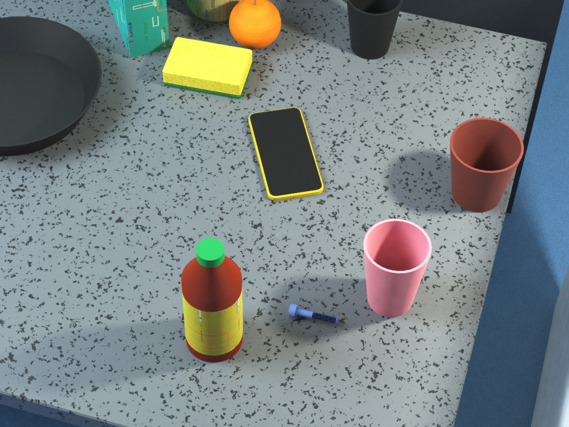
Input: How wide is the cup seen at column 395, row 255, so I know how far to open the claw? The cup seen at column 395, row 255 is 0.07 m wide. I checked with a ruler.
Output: 0.07 m.
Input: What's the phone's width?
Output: About 0.07 m.
